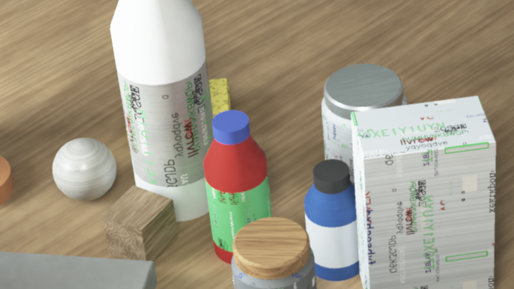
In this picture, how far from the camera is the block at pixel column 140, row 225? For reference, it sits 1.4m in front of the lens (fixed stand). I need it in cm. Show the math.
Distance from the camera ≈ 140.0 cm (as stated)
Answer: 140.0 cm
